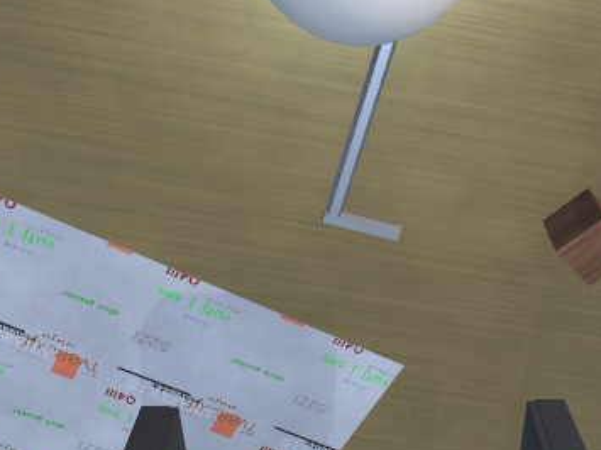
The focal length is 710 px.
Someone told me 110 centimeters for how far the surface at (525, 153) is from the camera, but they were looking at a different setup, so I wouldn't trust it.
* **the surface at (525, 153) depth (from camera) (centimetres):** 22
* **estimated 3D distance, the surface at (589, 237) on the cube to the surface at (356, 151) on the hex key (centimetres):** 8
